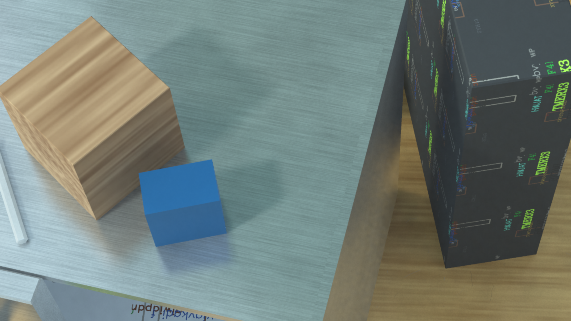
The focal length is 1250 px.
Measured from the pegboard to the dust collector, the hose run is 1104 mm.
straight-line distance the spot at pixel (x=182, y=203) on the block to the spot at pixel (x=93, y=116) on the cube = 57 mm
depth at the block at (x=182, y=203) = 572 mm
